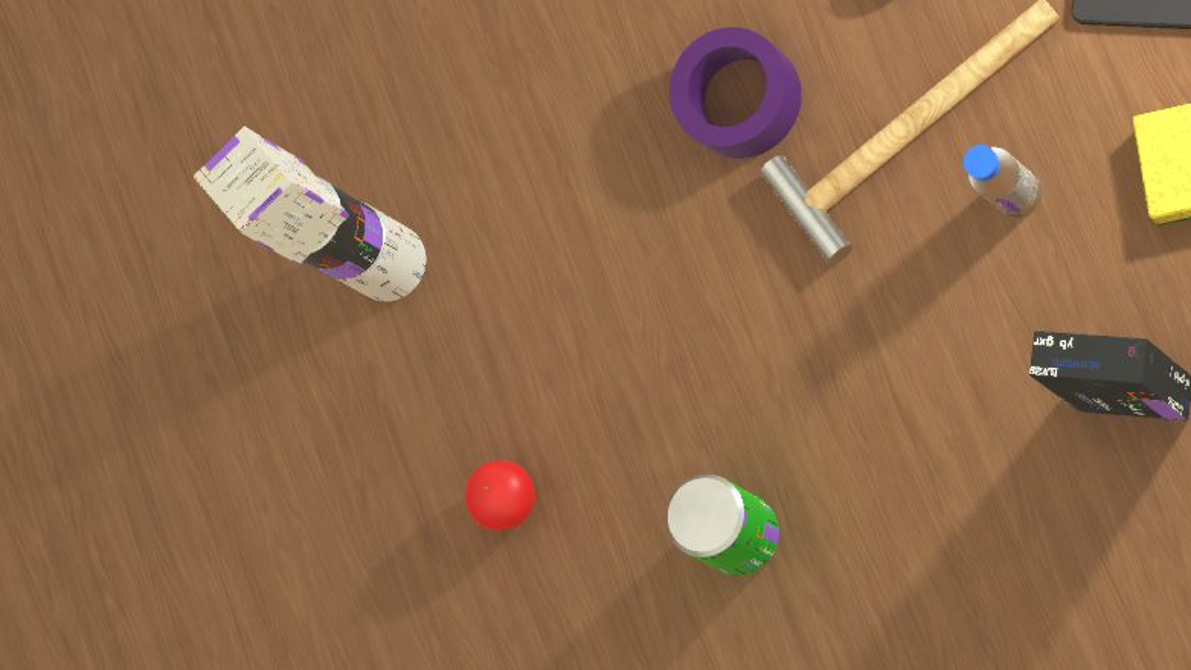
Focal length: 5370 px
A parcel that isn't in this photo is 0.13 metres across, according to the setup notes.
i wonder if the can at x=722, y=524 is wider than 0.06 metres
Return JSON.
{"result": true}
